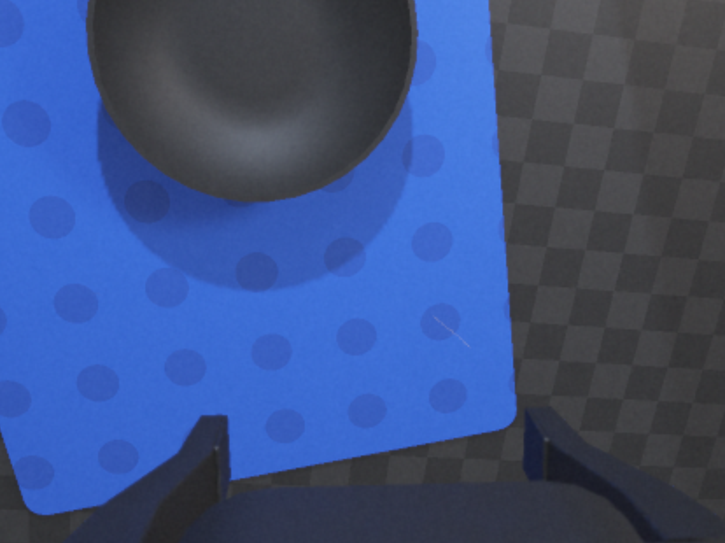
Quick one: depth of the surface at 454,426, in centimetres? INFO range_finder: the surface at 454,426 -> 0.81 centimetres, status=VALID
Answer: About 47 centimetres, going by the photo. Is 0.81 centimetres a typo?
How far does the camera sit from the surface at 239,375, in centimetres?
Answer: 43.6 centimetres
